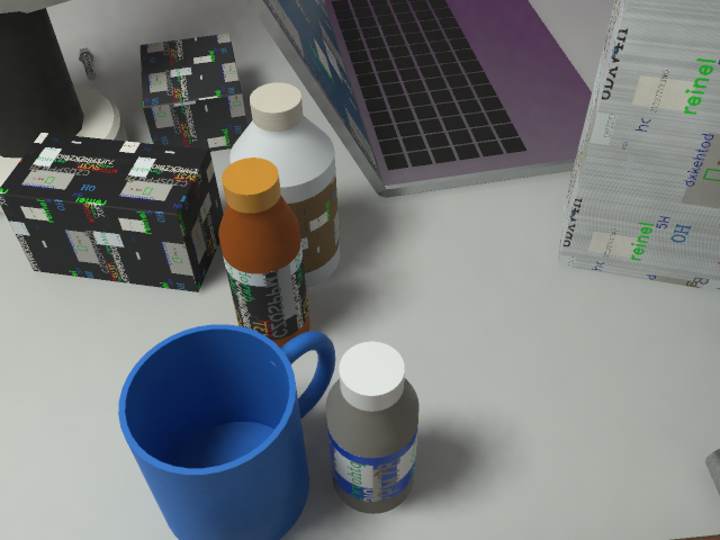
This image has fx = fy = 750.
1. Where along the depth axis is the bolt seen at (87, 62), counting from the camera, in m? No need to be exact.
about 0.69 m
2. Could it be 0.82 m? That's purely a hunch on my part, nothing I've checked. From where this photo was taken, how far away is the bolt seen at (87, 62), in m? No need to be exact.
about 0.69 m
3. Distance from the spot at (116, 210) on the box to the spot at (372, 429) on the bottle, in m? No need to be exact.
about 0.22 m
